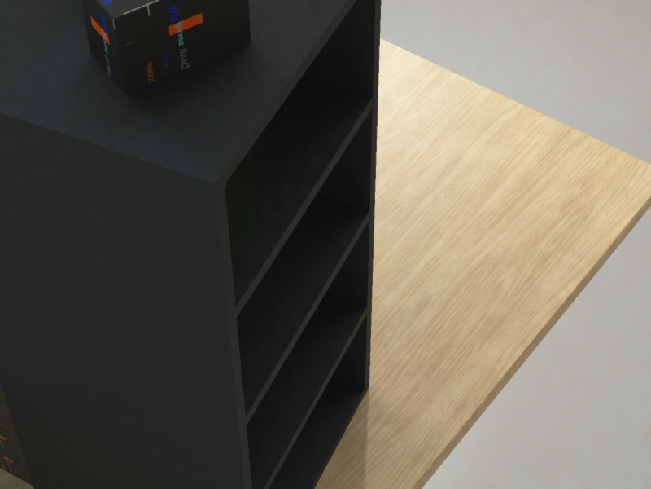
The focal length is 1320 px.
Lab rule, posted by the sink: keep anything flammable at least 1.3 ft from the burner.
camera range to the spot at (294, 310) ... 4.6 ft
